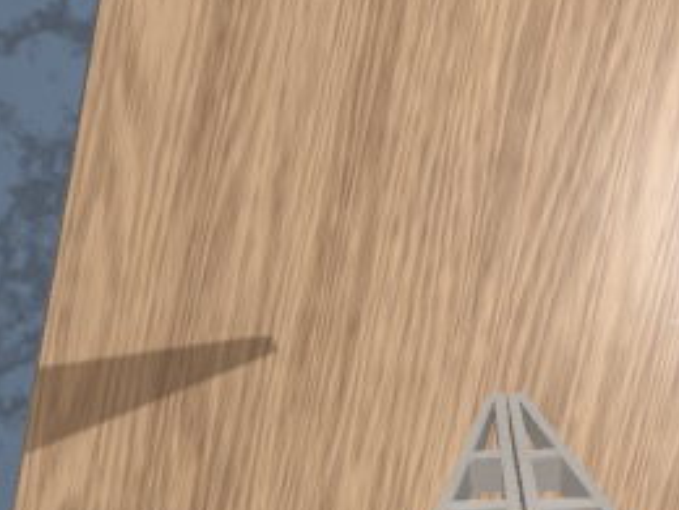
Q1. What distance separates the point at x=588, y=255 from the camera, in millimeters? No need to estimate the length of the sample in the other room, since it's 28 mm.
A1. 206

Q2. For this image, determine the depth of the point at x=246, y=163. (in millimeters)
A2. 211

